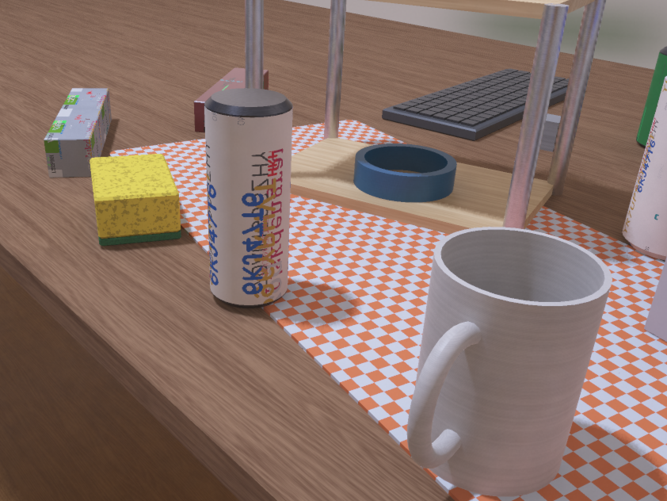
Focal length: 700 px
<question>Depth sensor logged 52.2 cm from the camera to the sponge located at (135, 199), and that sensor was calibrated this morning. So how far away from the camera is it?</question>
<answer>52.2 cm.</answer>
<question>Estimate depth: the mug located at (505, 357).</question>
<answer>29 cm.</answer>
